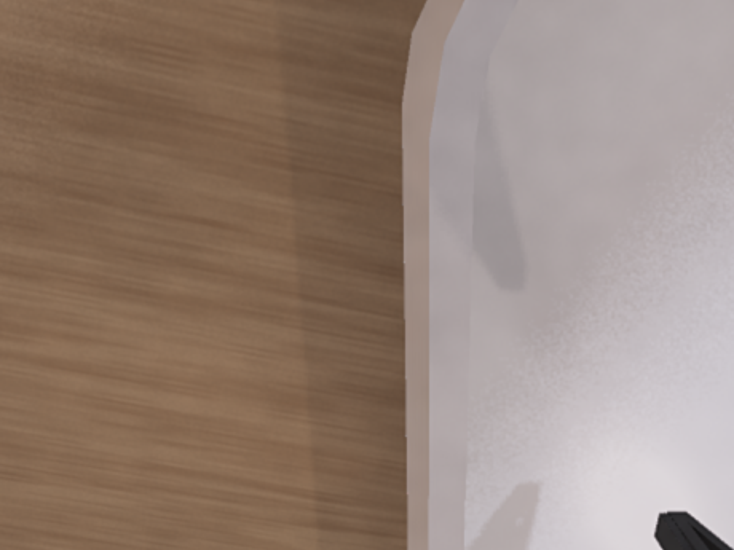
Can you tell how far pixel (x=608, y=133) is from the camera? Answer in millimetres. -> 120 mm.
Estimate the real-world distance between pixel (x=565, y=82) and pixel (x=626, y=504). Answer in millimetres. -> 88 mm.
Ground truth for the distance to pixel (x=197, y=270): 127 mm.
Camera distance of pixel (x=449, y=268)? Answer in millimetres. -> 94 mm.
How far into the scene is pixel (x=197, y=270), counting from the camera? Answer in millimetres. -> 127 mm.
